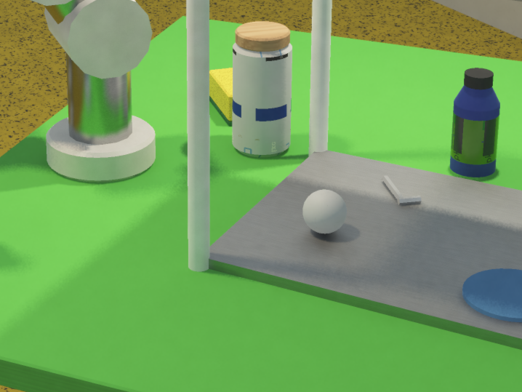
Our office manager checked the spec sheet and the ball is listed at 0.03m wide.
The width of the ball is 0.03m.
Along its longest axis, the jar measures 0.11m.
